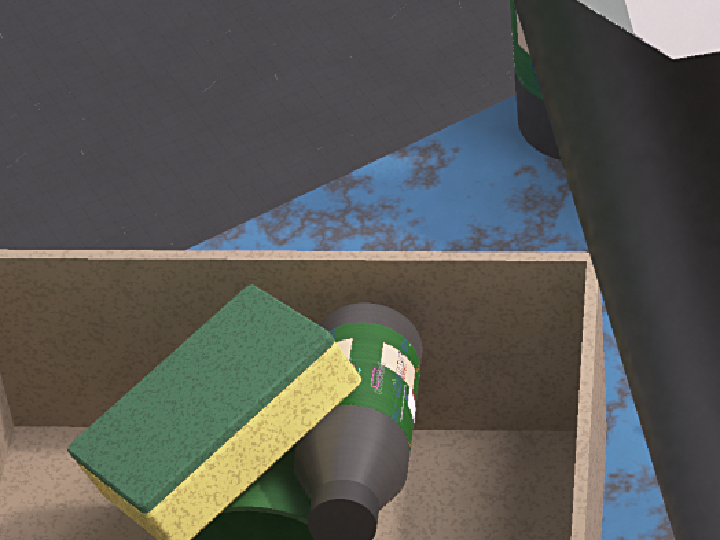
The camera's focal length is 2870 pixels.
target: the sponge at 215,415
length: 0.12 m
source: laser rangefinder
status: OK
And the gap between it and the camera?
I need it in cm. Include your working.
Physical size = 12.0 cm (given)
Edge pixels: (116, 505), (314, 323)
Size in pixels = √((314 - 116)² + (505 - 323)²) = 269 px
Depth = focal length × physical size / size in pixels = 2870 × 12.0 / 269 = 128.0 cm
